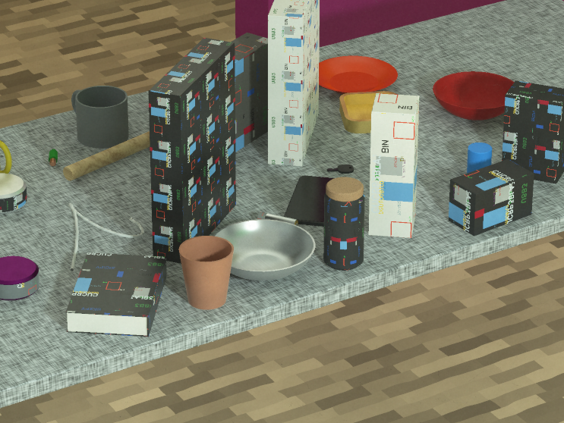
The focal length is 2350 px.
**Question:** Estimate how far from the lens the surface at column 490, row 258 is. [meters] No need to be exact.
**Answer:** 5.1 m

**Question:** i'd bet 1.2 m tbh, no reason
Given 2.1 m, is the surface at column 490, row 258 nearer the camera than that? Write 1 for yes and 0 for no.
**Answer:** 0

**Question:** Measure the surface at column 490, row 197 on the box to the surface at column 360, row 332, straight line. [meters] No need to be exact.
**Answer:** 1.1 m

